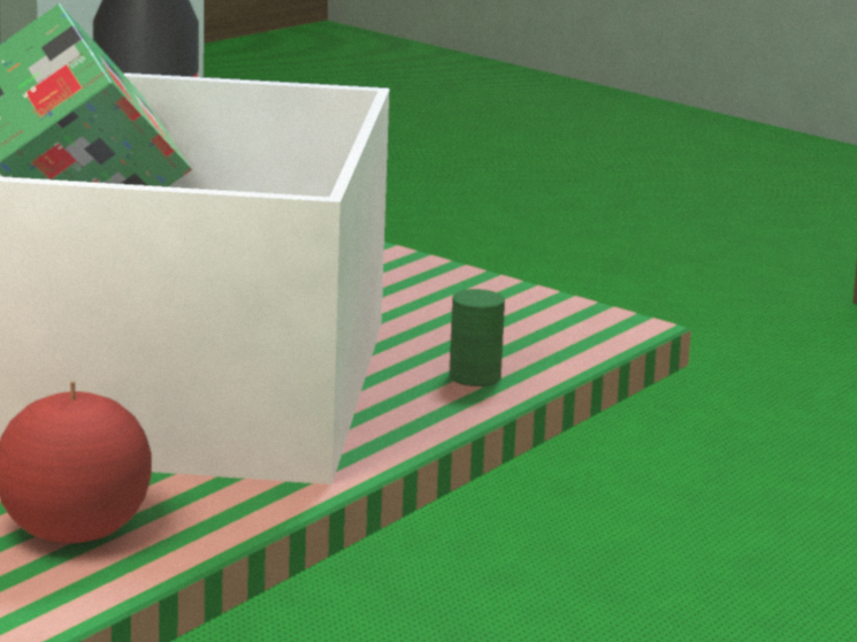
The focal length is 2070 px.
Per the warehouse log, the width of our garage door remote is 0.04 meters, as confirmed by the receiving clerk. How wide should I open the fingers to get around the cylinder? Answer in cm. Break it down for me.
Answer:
Depth ≈ 133.3 cm
Edges: (451, 336), (503, 338)
Size in pixels = √((503 - 451)² + (338 - 336)²) = 52 px
Actual size = depth · size in pixels / focal length = 133.3 · 52 / 2070 = 3.3 cm
